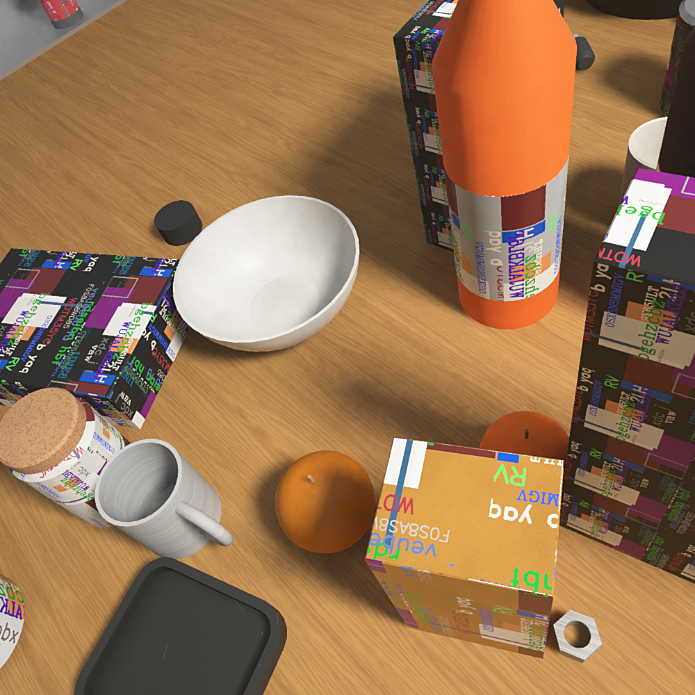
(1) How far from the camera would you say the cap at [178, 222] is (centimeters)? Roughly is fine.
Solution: About 70 cm from the camera.
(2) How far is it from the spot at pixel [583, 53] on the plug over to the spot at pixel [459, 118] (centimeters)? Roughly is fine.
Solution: My estimate is 42 cm.
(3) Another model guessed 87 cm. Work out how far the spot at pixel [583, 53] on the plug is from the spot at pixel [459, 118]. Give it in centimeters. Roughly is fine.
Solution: They're about 42 cm apart.
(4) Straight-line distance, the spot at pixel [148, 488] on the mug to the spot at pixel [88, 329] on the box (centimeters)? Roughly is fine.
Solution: Looks like 17 cm.
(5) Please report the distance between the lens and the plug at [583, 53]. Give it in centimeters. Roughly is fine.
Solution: Around 72 cm.
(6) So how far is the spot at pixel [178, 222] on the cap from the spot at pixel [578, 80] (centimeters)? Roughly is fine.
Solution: Just about 48 cm.
